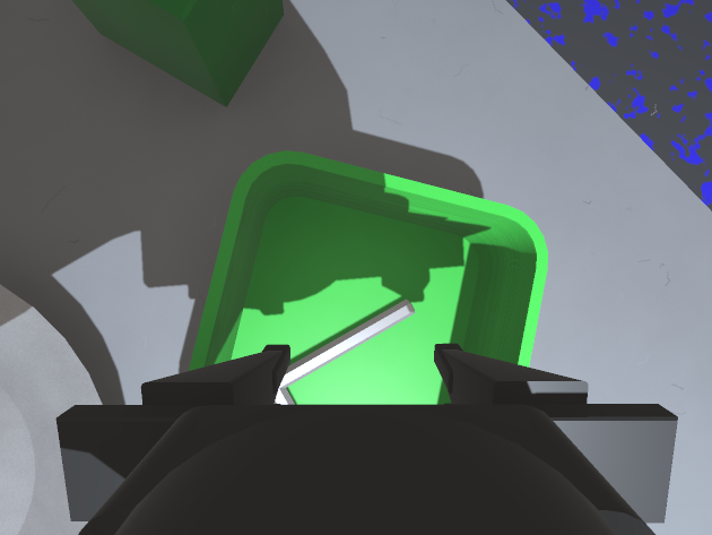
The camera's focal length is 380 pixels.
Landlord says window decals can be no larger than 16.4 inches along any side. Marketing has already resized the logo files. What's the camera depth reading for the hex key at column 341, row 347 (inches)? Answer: 6.4 inches.
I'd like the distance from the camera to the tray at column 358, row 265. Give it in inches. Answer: 6.8 inches.
